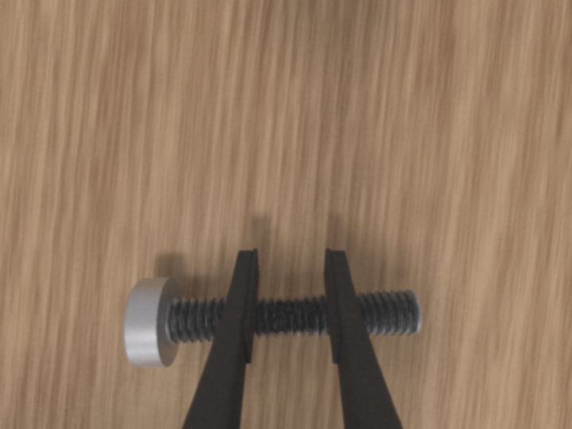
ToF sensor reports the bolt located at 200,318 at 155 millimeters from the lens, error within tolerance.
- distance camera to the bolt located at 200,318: 155 millimeters
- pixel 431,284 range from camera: 182 millimeters
